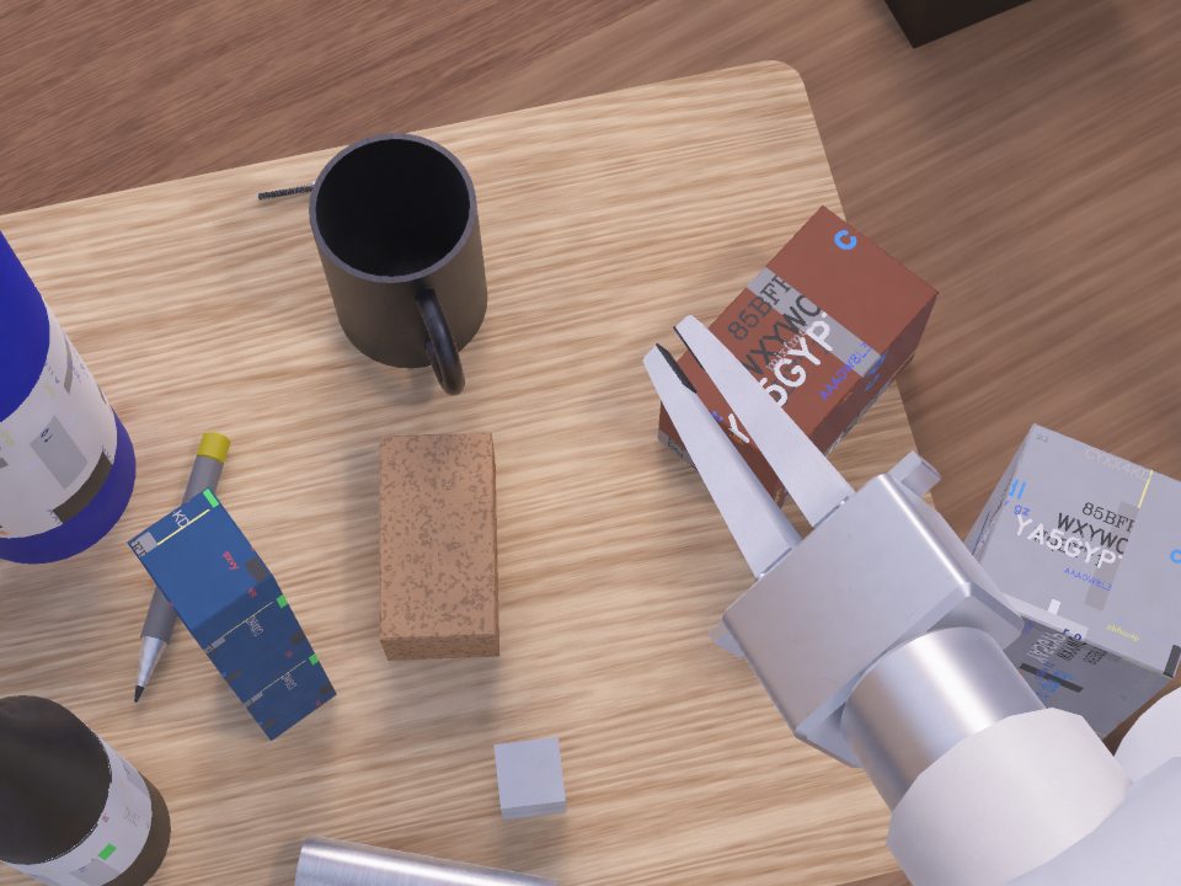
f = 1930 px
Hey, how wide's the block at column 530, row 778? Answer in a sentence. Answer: The width of the block at column 530, row 778 is 2.7 cm.
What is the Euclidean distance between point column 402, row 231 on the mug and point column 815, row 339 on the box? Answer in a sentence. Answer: A straight line from point column 402, row 231 on the mug to point column 815, row 339 on the box would be 22.4 cm long.
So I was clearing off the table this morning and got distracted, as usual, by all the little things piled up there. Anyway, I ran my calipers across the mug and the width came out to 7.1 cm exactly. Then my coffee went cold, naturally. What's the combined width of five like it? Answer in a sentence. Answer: Going by the figure you gave, it's 35.5 cm.
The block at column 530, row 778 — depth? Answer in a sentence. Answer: The distance between the lens and the block at column 530, row 778 is 83.2 cm.
